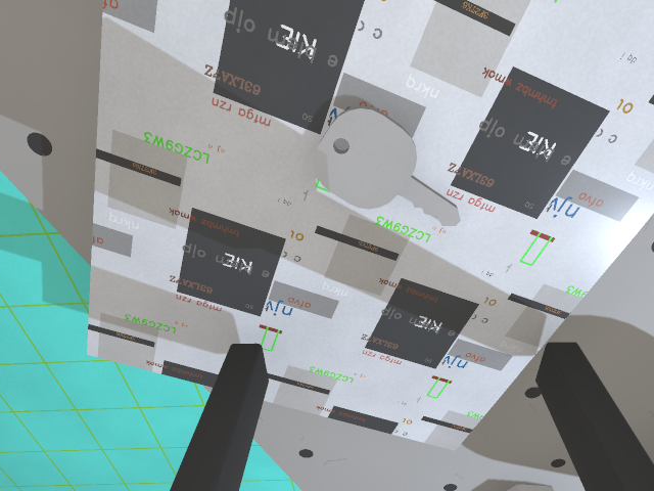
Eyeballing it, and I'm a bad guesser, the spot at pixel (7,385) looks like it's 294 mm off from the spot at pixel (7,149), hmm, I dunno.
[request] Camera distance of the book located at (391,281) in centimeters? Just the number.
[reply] 12.1
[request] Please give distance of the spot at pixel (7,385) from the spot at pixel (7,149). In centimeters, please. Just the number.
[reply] 11.7
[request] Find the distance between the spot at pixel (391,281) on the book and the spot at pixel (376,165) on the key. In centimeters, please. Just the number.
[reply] 3.9
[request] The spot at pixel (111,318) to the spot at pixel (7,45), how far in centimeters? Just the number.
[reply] 8.3
